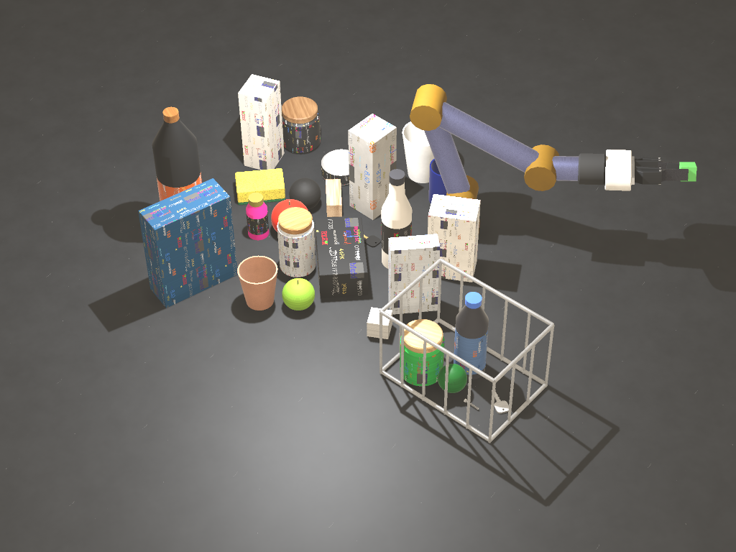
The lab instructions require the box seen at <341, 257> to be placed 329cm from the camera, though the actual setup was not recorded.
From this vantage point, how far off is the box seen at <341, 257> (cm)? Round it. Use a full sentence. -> In camera coordinates, the box seen at <341, 257> has a depth of 297cm.
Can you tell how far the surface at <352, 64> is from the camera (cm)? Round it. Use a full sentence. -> The surface at <352, 64> sits 352cm from the camera.
